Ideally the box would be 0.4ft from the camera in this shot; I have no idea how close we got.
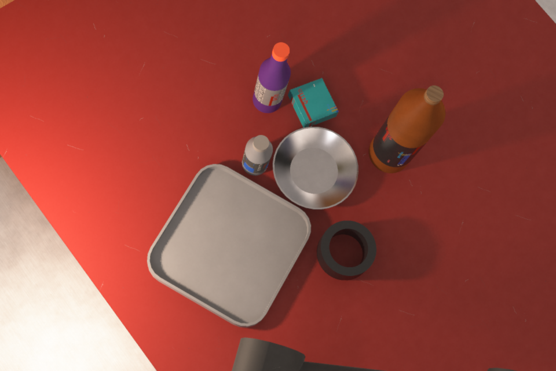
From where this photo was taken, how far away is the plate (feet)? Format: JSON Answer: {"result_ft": 5.5}
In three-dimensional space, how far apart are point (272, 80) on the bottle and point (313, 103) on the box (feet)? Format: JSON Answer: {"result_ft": 0.5}
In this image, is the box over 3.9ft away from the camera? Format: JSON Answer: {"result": true}
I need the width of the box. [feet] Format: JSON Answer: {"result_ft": 0.3}
